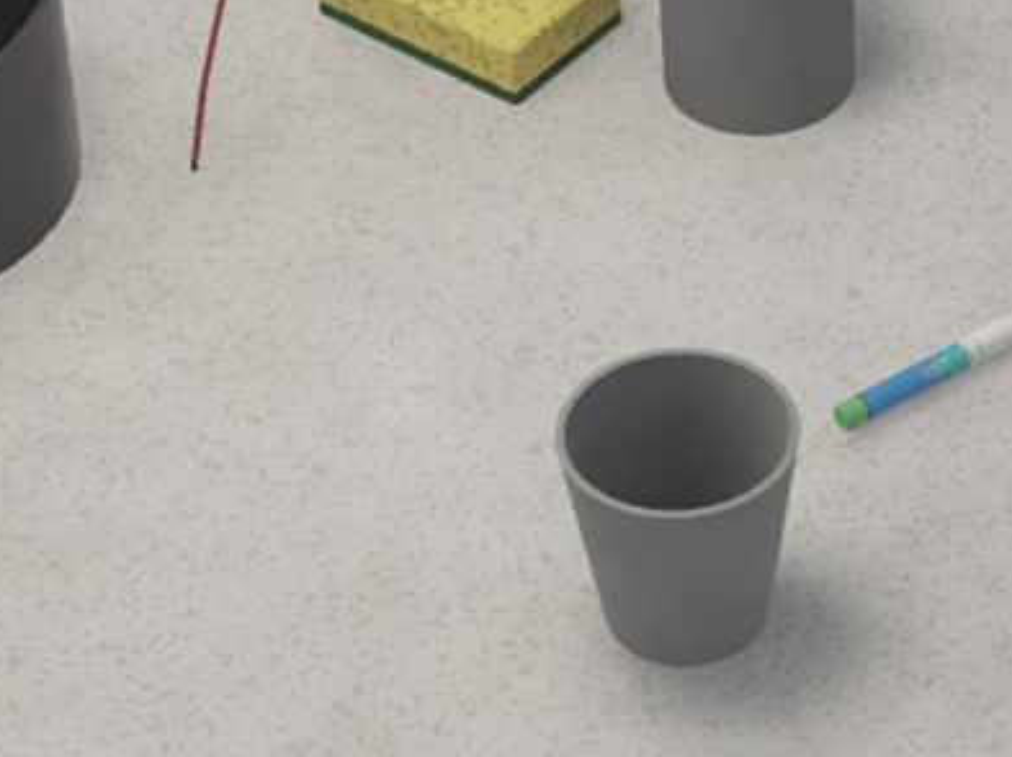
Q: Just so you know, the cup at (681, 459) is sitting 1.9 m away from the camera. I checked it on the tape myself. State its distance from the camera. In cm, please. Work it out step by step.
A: Depth = 190.0 cm (as stated)
No estimate is needed, so the answer is 190.0 cm.
